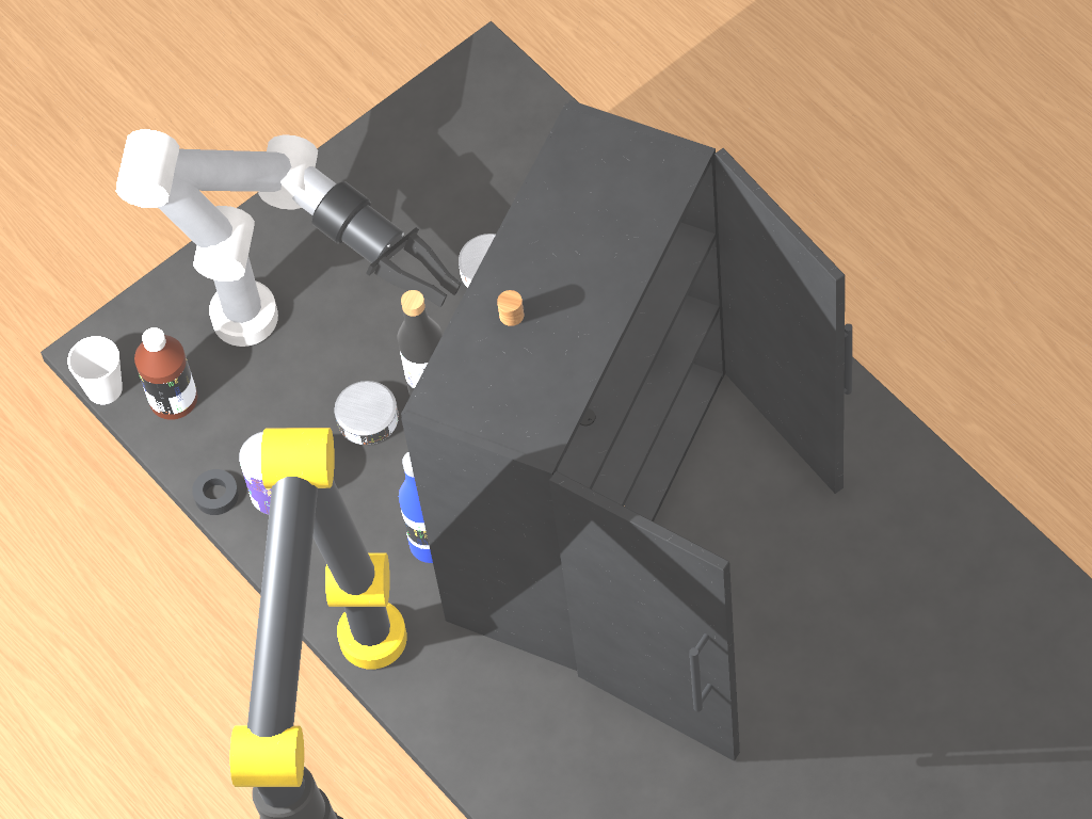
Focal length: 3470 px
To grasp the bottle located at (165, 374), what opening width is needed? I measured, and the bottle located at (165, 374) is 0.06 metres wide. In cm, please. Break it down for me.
Physical span = 6.0 cm (your figure)
So the width is 6.0 cm.
